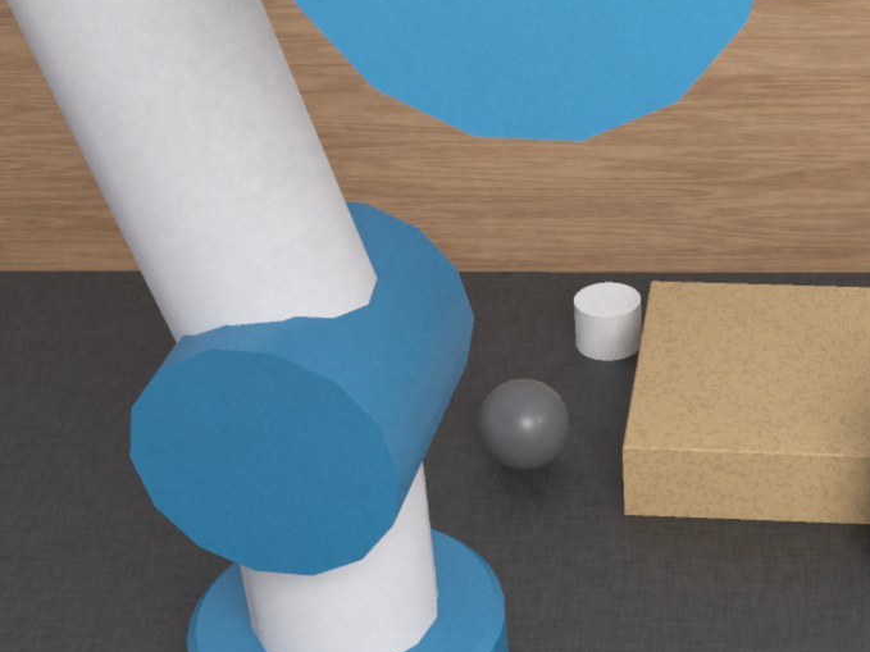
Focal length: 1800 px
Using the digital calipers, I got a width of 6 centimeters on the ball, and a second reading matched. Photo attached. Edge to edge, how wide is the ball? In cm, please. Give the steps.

Real size ~ 6.0 cm (as stated)
Answer: 6.0 cm
